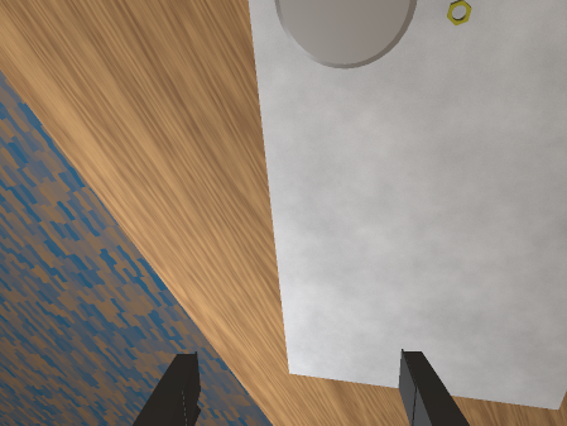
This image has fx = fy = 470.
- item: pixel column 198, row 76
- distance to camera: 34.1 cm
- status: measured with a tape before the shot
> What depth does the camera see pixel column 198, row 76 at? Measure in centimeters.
It's 34.1 centimeters.
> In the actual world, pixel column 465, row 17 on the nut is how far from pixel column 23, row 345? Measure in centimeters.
207.9 centimeters
